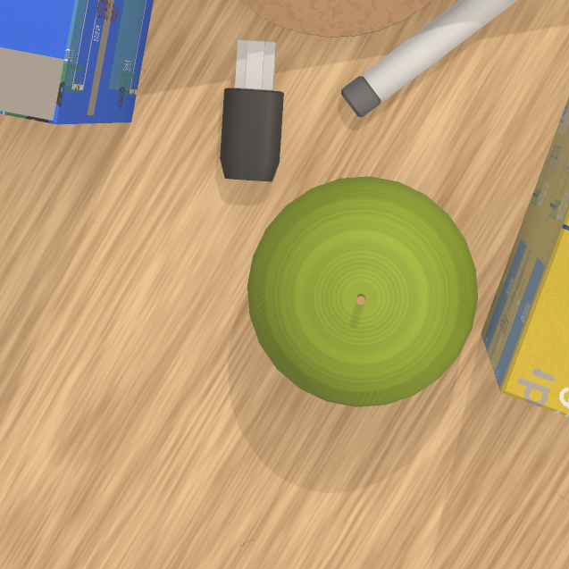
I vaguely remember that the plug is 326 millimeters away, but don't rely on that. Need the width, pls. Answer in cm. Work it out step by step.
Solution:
Distance ≈ 87.0 cm
Opposite edges: (223, 108), (282, 112)
Size in the image = √((282 - 223)² + (112 - 108)²) = 59 px
Focal length ≈ 2840 px
Actual size = distance × size in the image / focal length = 87.0 × 59 / 2840 = 1.8 cm
